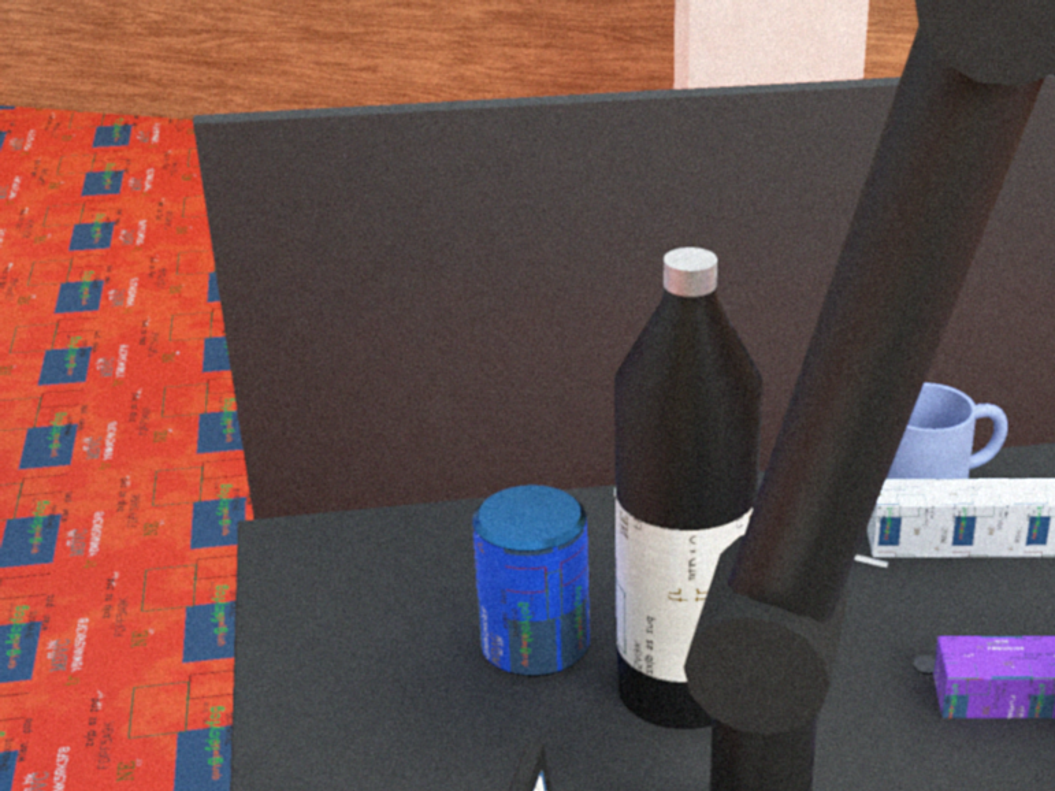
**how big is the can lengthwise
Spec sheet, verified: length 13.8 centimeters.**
13.8 centimeters

